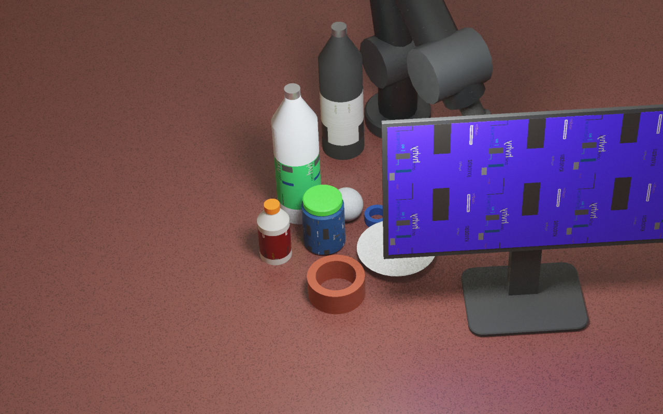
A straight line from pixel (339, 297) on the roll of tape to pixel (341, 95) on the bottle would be 0.45 m long.
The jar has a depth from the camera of 2.81 m.
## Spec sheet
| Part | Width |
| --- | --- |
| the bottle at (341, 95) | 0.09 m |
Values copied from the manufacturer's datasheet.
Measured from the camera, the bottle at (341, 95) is 3.1 m away.
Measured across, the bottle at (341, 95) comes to 0.09 m.
